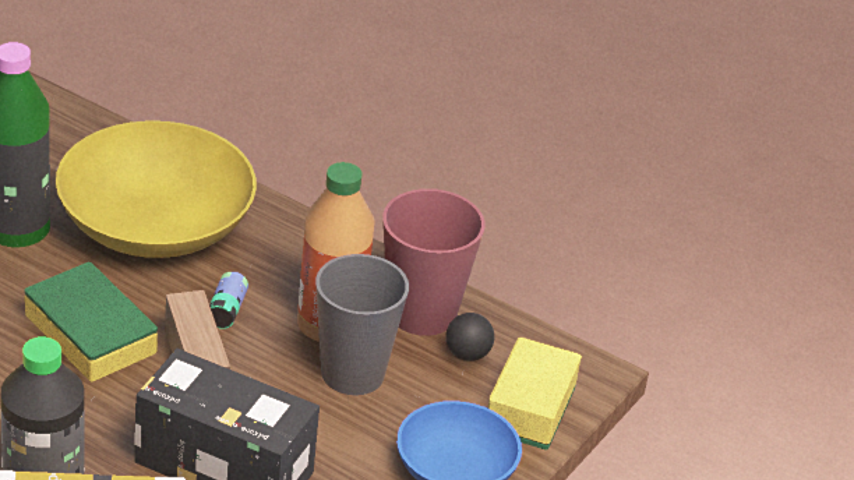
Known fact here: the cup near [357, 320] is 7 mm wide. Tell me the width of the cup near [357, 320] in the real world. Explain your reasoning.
7 mm can't be right, so I'll go by the picture.
Distance from the camera ≈ 196.9 cm
Edge pixels: (318, 324), (398, 324)
Apparent size = 398 − 318 = 80 px
Focal length ≈ 2340 px
Physical size = distance from the camera × apparent size ÷ focal length = 196.9 × 80 ÷ 2340 = 6.7 cm
